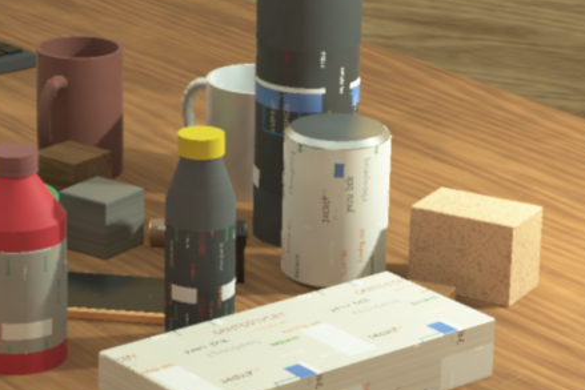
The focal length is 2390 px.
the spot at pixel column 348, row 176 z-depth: 1.64 m
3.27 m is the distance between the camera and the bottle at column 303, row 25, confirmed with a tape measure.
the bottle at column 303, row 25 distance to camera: 3.27 m
